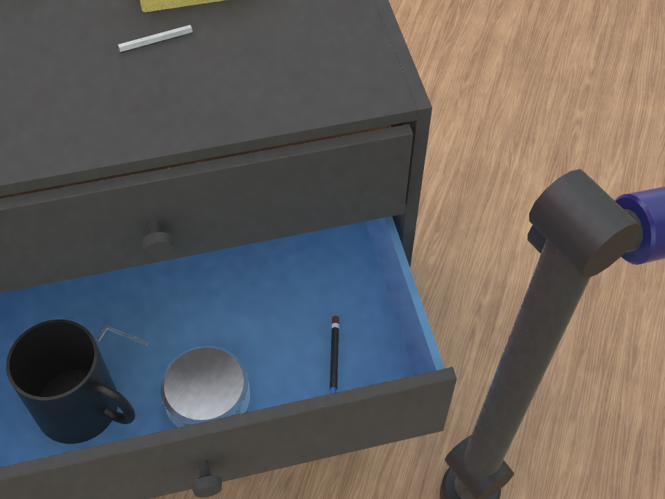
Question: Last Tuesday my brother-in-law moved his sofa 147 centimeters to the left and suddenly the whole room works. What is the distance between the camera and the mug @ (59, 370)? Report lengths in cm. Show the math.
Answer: Physical size ≈ 12.4 cm
Edge pixels: (33, 327), (95, 436)
Apparent size = √((95 − 33)² + (436 − 327)²) = 125 px
Focal length ≈ 920 px
Depth = focal length × physical size / apparent size = 920 × 12.4 / 125 = 91.3 cm
